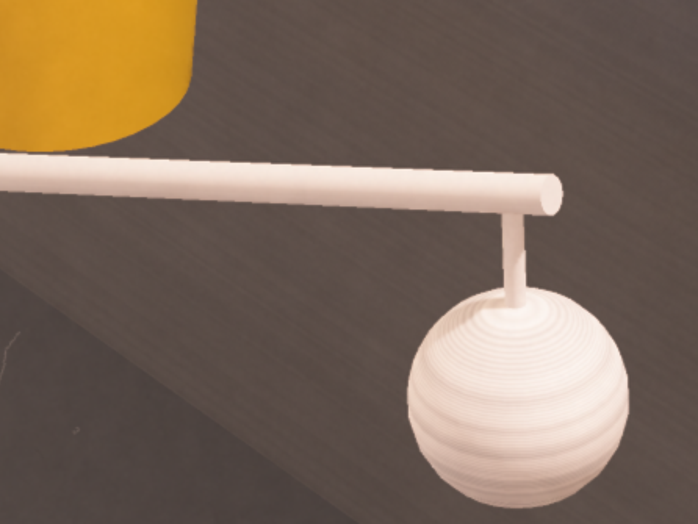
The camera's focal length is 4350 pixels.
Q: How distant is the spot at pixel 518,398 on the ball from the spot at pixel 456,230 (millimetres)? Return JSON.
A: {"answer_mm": 301}
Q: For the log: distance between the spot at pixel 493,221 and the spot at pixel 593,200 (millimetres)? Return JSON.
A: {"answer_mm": 44}
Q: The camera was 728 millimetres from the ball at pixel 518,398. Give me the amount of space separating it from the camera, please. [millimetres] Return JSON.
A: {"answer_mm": 728}
